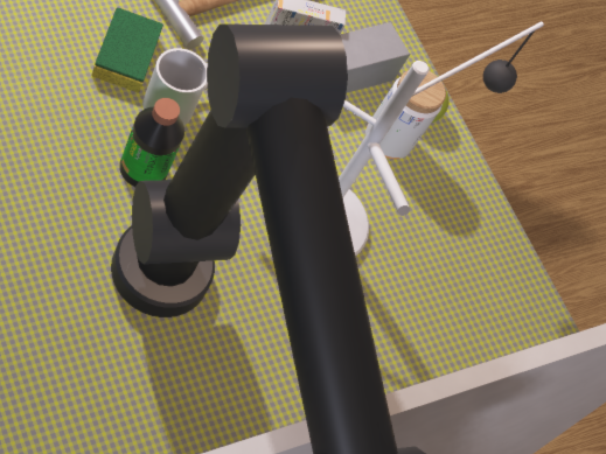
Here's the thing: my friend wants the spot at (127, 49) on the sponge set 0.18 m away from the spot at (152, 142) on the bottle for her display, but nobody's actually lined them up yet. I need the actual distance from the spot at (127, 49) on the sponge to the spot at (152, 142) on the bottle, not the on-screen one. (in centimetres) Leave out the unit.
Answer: 19.7
